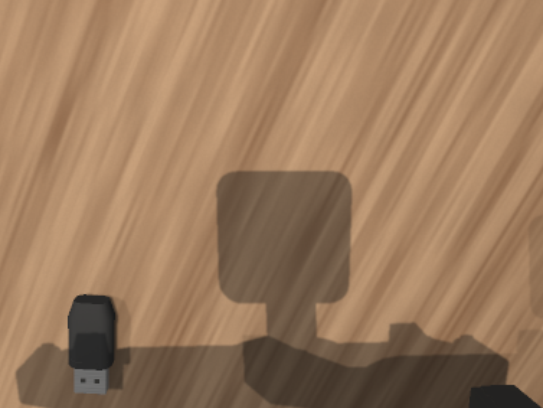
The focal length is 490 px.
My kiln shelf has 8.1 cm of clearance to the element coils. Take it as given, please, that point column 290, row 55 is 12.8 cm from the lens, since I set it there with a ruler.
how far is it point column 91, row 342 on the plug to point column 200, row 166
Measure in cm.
about 5.8 centimetres
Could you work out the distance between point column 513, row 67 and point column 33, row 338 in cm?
about 15.3 centimetres
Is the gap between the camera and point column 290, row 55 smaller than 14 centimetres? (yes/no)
yes
